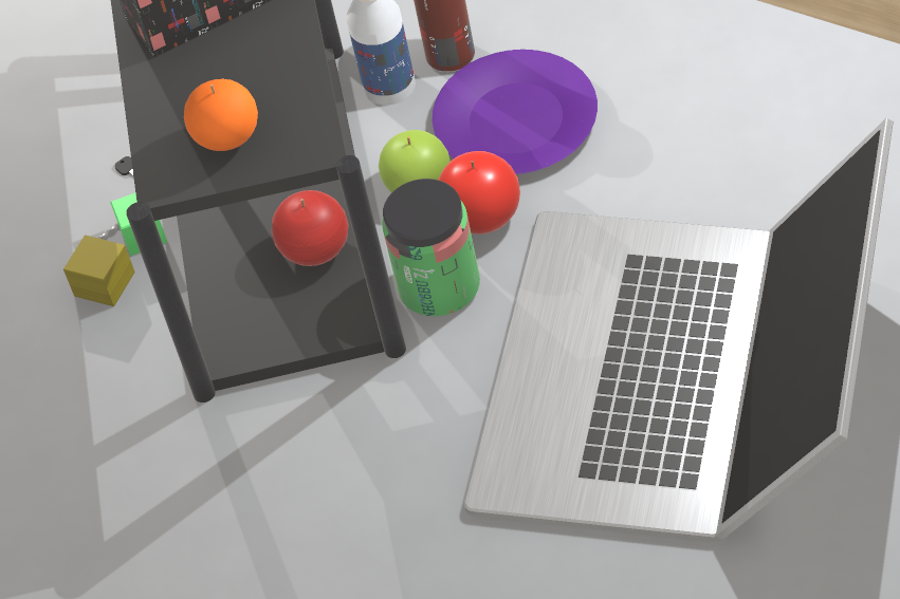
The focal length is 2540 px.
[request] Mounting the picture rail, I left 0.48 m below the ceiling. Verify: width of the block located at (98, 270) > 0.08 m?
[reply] no
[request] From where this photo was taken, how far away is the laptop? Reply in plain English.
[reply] Around 2.44 m.
